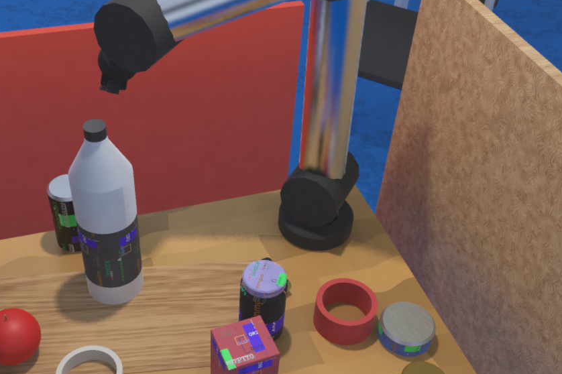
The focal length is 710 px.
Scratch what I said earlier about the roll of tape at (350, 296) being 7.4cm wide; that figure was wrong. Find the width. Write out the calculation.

Distance from the camera ≈ 106.7 cm
Edge pixels: (315, 304), (374, 319)
Span in pixels = √((374 − 315)² + (319 − 304)²) = 61 px
Physical span = distance from the camera × span in pixels ÷ focal length = 106.7 × 61 ÷ 710 = 9.2 cm
